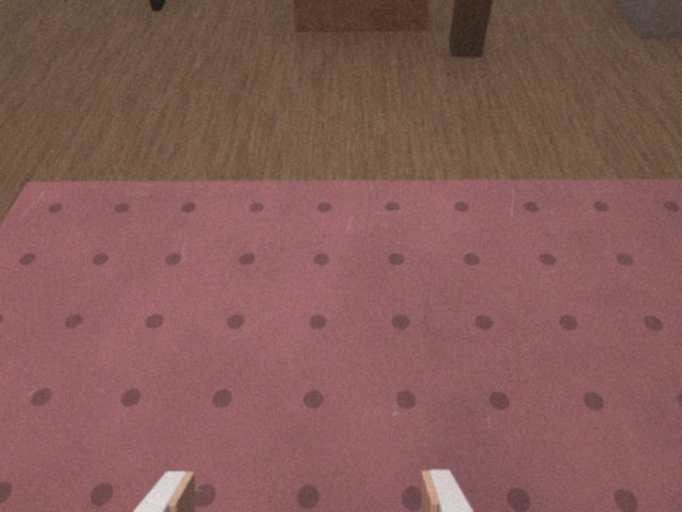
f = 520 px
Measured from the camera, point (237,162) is 178.2 cm away.
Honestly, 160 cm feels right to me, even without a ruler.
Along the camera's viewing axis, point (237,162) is 178.2 cm out.
